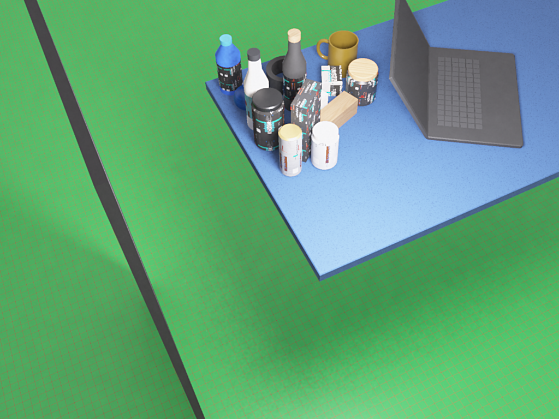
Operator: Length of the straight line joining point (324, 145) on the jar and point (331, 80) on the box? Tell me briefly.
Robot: About 0.27 meters, straight-line.
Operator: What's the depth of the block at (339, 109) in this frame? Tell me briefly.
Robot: Approximately 1.54 meters.
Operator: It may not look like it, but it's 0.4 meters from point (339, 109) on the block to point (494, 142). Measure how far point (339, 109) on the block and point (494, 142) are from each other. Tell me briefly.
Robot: 0.4 meters
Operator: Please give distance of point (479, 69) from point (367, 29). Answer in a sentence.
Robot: I get 0.36 meters.
